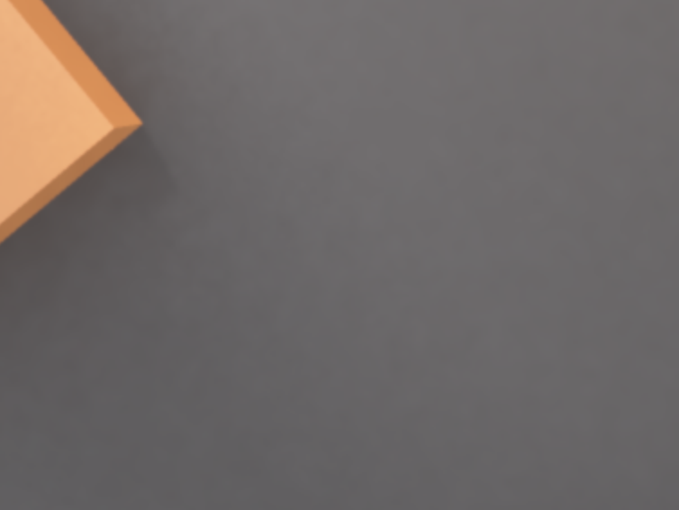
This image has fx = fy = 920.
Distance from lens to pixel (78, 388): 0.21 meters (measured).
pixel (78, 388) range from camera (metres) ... 0.21
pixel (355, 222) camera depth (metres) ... 0.2
